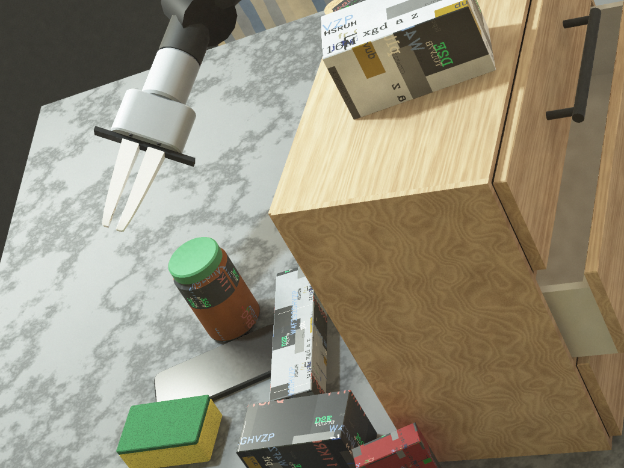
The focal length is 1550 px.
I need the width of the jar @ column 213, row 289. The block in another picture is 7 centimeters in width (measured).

7 centimeters

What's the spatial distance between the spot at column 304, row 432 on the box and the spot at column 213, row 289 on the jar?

26 centimeters

